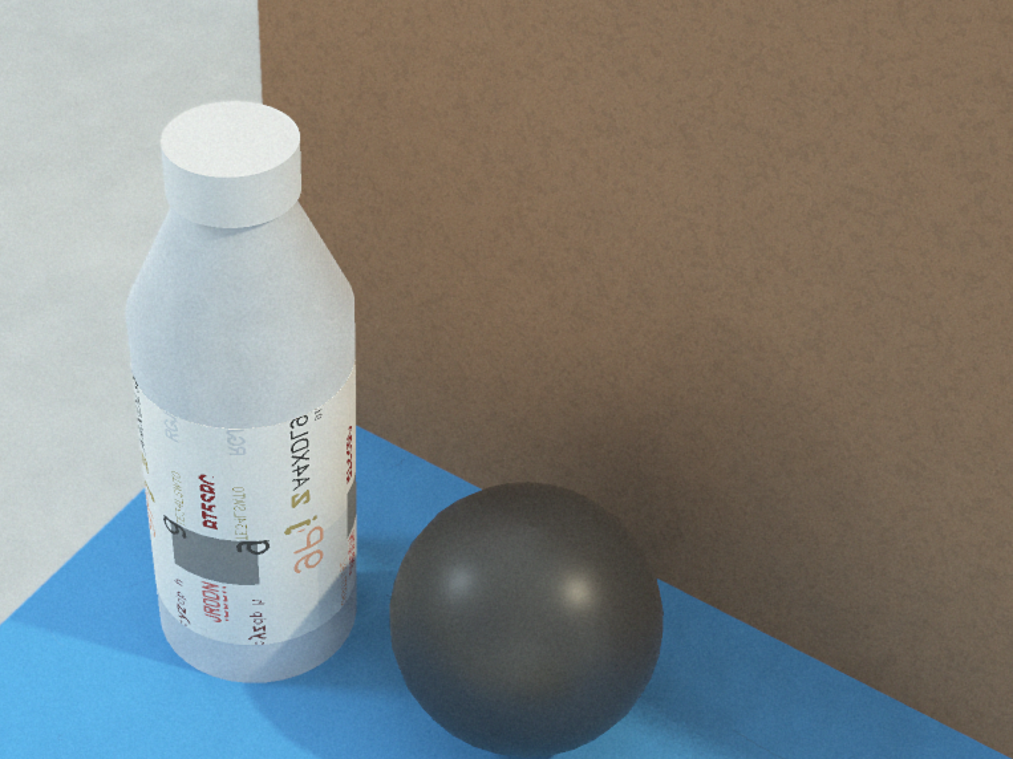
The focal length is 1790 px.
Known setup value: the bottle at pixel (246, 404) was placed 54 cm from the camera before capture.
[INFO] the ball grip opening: 8.6 cm
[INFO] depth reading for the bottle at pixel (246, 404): 54 cm
